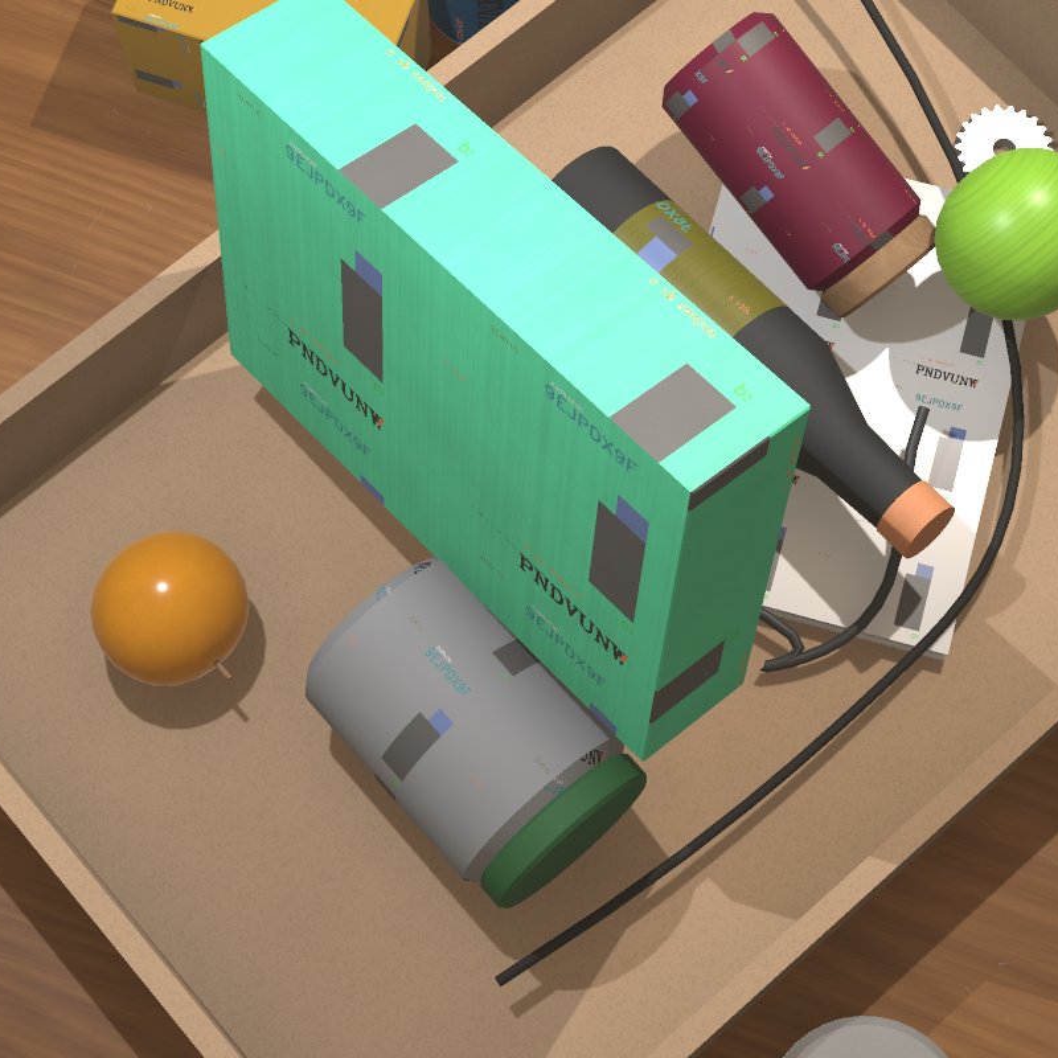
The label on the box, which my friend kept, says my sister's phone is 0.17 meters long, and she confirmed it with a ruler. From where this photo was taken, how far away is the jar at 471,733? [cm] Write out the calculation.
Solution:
True span ≈ 14.0 cm
Edge pixels: (348, 615), (584, 852)
Apparent span = √((584 - 348)² + (852 - 615)²) = 334 px
Focal length ≈ 2310 px
Depth = focal length × true span / apparent span = 2310 × 14.0 / 334 = 96.8 cm
